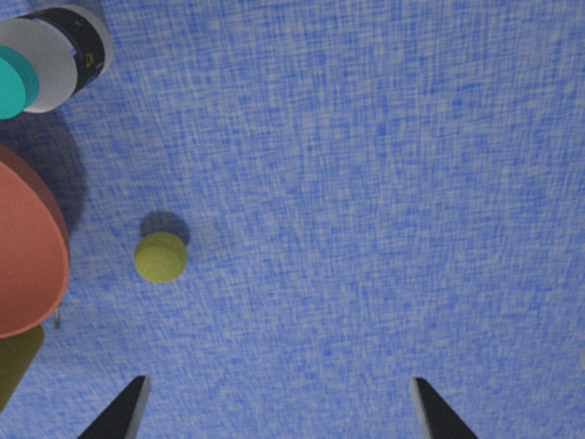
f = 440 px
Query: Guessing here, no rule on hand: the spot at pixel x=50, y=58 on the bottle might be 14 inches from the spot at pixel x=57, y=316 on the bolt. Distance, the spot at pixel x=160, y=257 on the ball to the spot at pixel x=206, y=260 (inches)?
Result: Approximately 2.1 inches.
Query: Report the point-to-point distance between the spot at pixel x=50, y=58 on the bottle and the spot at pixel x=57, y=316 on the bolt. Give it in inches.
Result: Approximately 10.3 inches.
